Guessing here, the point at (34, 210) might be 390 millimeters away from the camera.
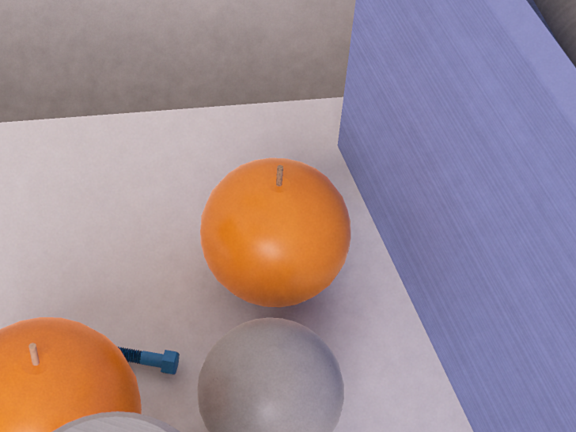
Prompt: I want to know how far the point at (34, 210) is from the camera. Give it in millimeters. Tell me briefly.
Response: Looks like 511 millimeters.

